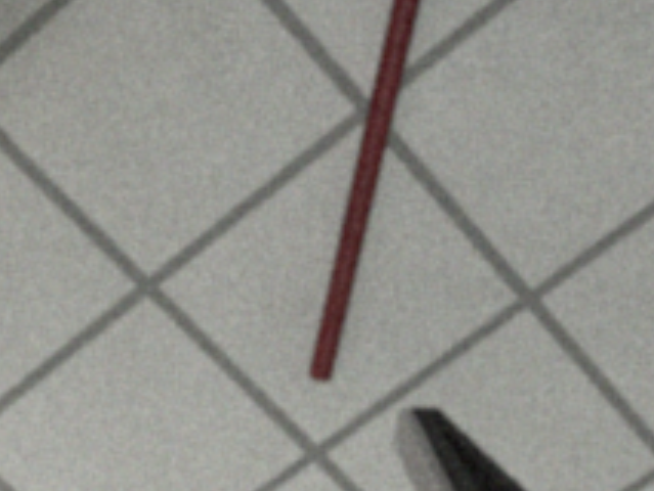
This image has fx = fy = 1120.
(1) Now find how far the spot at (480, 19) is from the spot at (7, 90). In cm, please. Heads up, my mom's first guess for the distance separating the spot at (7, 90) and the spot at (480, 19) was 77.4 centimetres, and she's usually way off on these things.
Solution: 6.9 centimetres
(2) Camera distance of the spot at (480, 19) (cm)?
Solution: 16.9 centimetres
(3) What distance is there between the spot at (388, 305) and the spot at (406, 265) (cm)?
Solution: 0.7 centimetres
